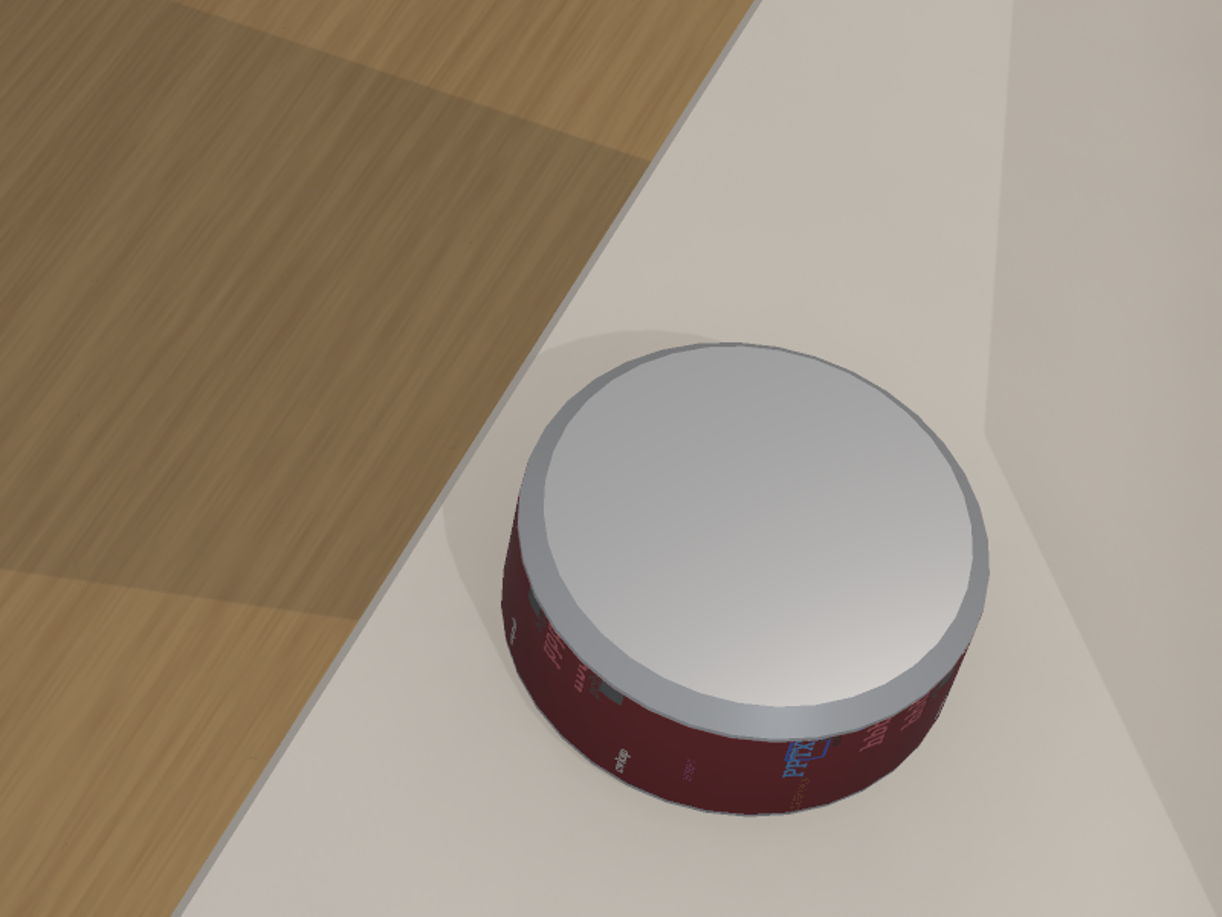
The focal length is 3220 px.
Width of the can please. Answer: Roughly 8.3 centimetres.
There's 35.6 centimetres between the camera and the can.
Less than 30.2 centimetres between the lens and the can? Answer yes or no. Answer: No
